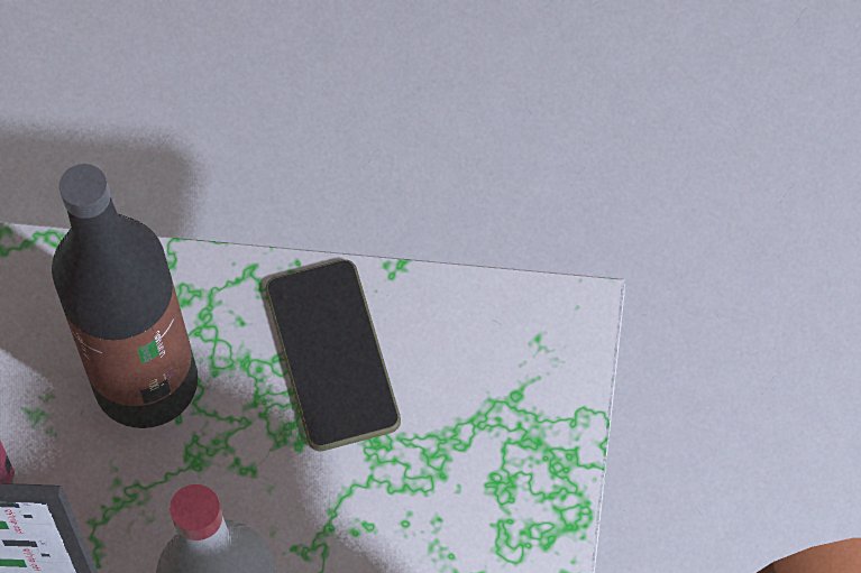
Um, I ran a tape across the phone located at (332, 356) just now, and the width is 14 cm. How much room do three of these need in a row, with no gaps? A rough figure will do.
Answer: 42 cm.
